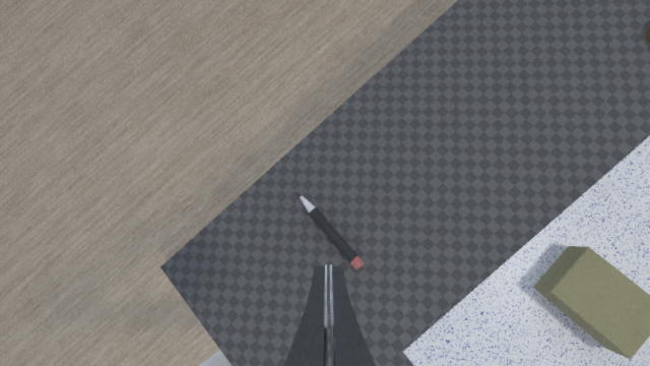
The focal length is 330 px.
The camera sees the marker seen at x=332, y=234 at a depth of 37.3 centimetres.
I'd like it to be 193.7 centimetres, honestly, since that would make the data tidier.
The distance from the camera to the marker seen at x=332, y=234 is 37.3 centimetres.
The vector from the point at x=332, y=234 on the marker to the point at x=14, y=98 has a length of 174.1 centimetres.
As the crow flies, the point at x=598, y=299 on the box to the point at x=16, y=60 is 206.3 centimetres.
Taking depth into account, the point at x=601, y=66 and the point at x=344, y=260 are 37 centimetres apart.
